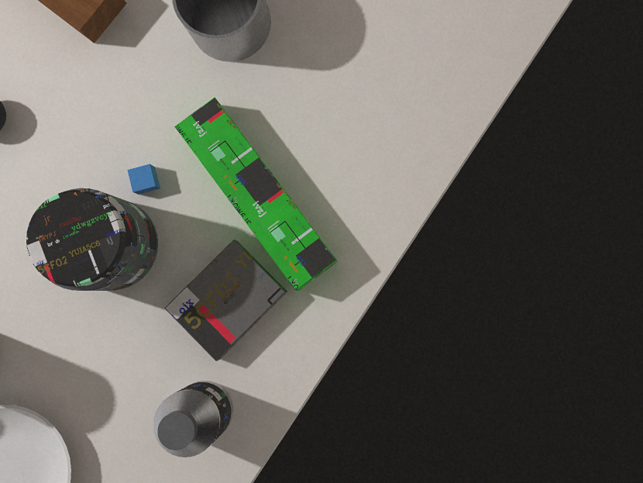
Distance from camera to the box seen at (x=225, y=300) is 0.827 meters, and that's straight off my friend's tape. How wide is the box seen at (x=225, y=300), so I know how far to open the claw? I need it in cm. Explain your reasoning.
Depth = 82.7 cm (from the question)
Edges: (190, 334), (261, 264)
Size in the image = √((261 - 190)² + (334 - 264)²) = 100 px
Focal length ≈ 950 px
Actual size = depth · size in the image / focal length = 82.7 · 100 / 950 = 8.7 cm
